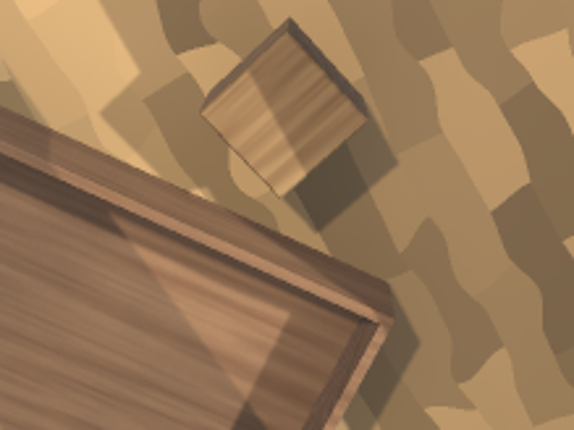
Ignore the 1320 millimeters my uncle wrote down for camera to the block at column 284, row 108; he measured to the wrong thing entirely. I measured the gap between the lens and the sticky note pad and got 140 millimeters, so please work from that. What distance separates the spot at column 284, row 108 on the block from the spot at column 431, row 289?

My estimate is 97 millimeters.

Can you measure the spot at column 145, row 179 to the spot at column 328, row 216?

roughly 65 millimeters

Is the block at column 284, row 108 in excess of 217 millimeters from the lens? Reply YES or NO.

YES.

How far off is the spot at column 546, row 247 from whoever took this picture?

Estimated at 397 millimeters.

